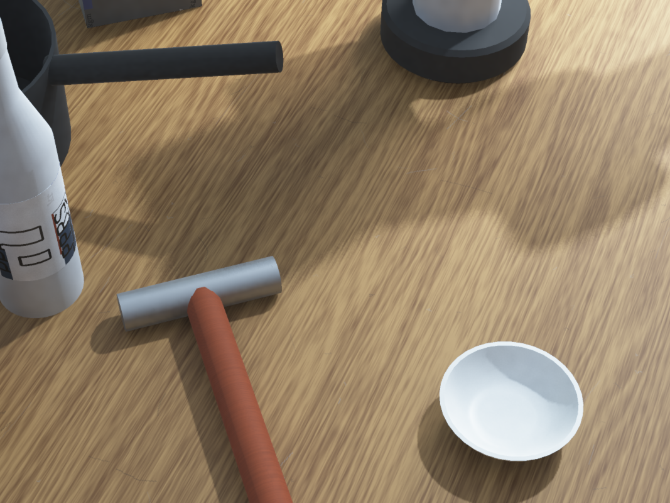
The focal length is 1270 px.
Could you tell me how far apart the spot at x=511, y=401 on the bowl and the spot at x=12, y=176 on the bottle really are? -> Around 347 mm.
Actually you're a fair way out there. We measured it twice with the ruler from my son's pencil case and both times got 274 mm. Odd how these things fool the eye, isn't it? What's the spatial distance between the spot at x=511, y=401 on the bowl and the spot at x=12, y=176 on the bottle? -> 274 mm.
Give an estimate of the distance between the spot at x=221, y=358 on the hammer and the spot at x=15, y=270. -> Around 118 mm.
